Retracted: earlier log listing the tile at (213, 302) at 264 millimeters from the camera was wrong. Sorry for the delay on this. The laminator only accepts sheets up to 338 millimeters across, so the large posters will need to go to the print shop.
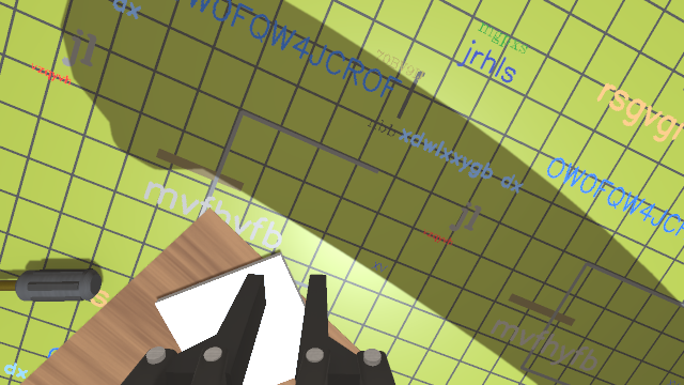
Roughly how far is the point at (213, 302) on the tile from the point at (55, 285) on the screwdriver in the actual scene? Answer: 92 millimeters.
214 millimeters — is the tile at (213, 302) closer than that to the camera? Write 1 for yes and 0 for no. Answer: 0
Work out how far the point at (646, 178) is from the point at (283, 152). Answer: 240 millimeters.
